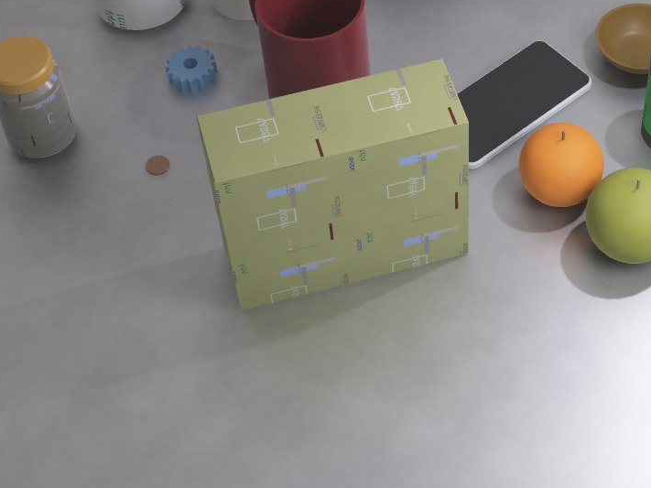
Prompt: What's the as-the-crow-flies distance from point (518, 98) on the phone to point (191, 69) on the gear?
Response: ~0.289 metres

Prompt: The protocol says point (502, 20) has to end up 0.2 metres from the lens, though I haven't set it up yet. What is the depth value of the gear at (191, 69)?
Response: ~1.353 metres

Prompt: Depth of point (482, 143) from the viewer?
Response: ~1.288 metres

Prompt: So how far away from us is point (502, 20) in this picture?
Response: ~1.382 metres

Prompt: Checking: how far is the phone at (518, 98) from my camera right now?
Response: ~1.314 metres

